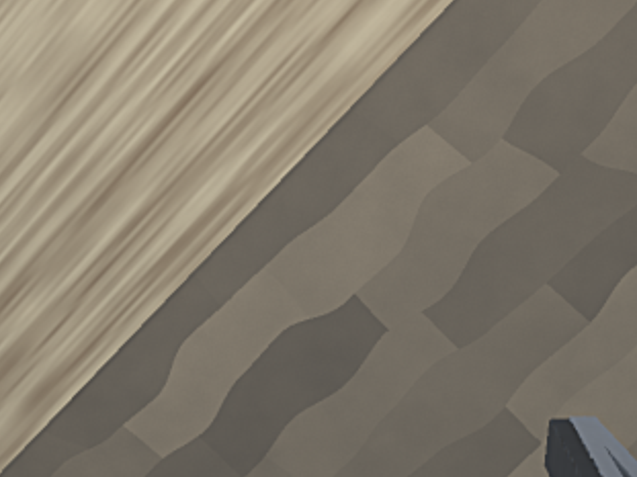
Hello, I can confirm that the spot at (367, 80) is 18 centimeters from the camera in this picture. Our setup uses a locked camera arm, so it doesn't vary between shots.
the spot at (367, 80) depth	18 centimeters
